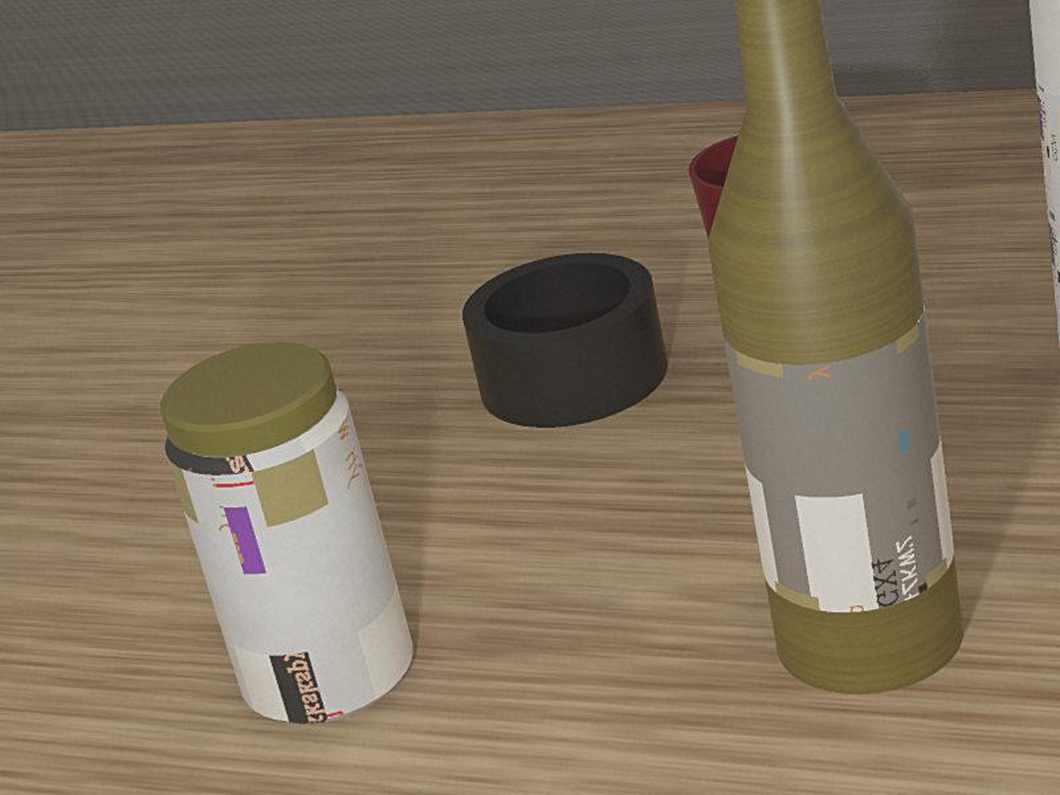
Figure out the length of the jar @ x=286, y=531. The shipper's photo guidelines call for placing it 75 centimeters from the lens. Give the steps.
Depth ≈ 90.5 cm
Endpoints: (232, 350), (346, 716)
Apparent size = √((346 - 232)² + (716 - 350)²) = 383 px
Focal length ≈ 2200 px
Real size = depth × apparent size / focal length = 90.5 × 383 / 2200 = 15.8 cm
